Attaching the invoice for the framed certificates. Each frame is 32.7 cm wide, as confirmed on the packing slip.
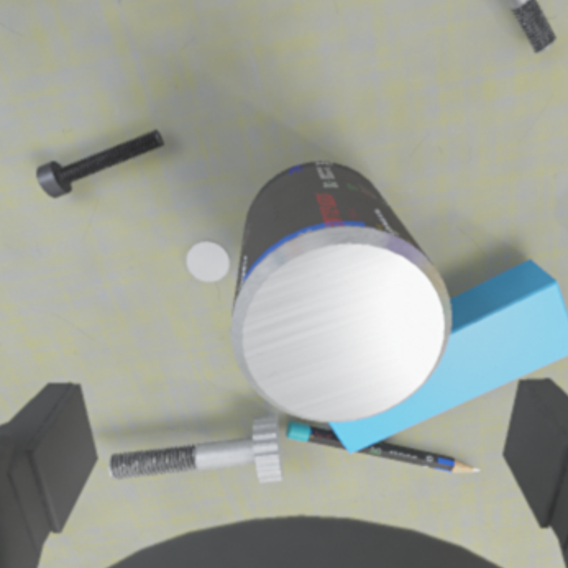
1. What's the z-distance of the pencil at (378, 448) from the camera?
31.7 cm.
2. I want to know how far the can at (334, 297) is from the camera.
16.5 cm.
